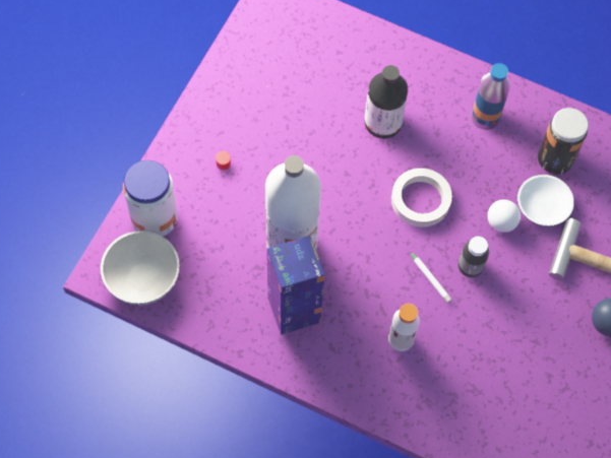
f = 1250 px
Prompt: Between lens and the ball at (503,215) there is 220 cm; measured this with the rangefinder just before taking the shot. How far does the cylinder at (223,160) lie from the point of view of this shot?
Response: 227 cm

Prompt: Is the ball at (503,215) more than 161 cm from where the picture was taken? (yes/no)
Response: yes

